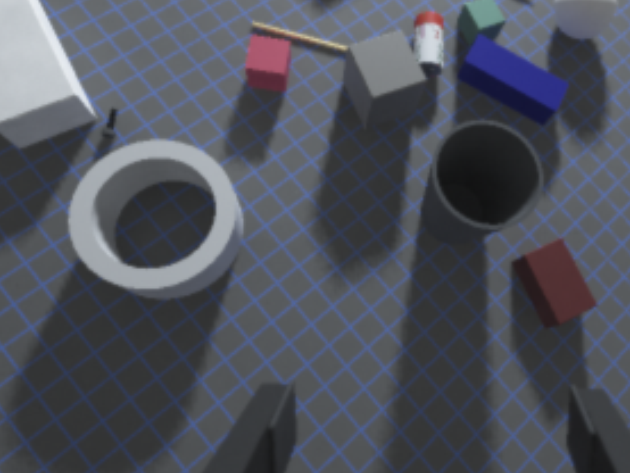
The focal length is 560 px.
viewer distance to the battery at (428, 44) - 18 inches
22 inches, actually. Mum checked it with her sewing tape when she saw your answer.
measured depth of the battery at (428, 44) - 22 inches
